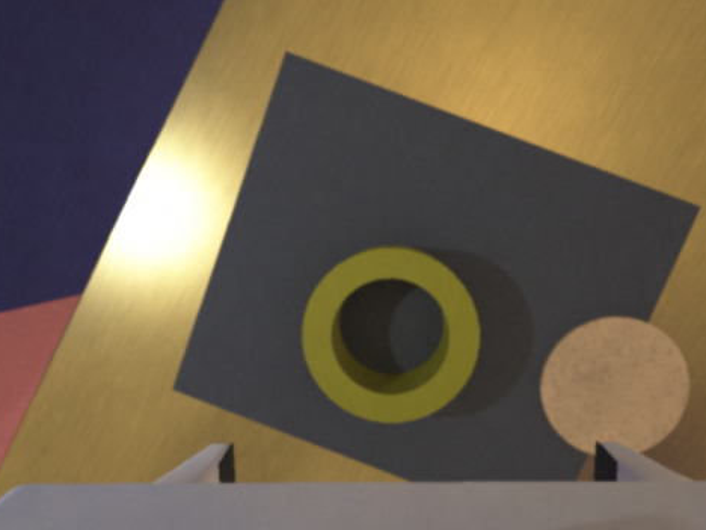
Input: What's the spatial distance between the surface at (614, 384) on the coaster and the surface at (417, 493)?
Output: Roughly 13.4 inches
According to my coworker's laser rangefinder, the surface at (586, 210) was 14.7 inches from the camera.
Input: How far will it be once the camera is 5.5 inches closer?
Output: 9.2 inches
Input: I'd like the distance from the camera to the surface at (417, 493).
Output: Roughly 3.6 inches
